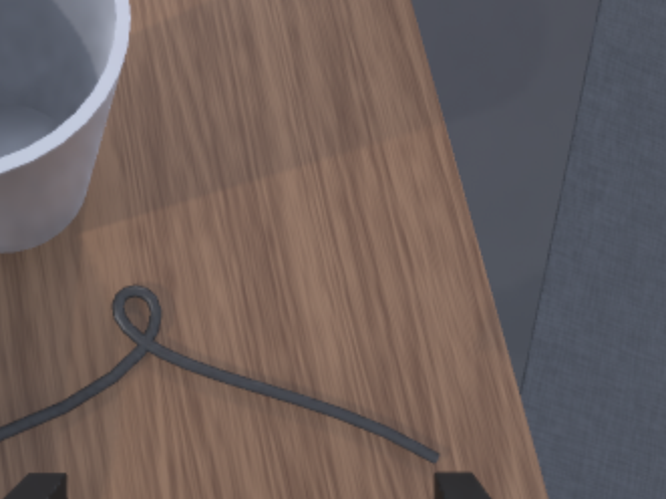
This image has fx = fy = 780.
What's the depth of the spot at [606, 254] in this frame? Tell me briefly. I'd say 139.6 cm.
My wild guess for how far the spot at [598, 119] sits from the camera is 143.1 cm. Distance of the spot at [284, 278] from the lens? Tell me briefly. I'd estimate 27.5 cm.
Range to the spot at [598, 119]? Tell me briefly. I'd say 146.2 cm.
